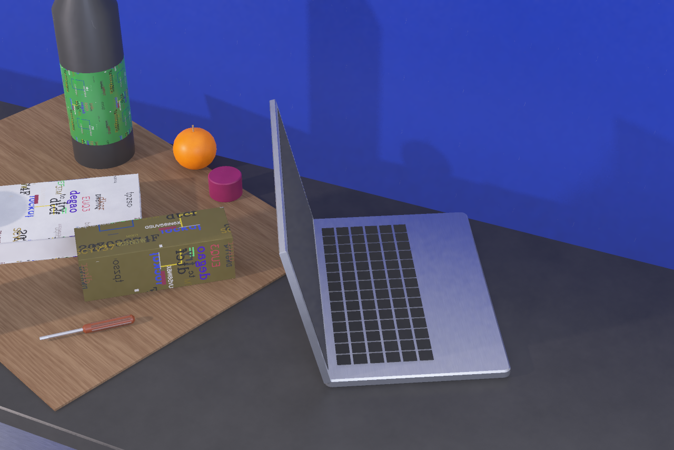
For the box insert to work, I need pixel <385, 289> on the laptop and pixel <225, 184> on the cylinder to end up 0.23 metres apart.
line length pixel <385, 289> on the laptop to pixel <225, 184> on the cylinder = 0.29 metres
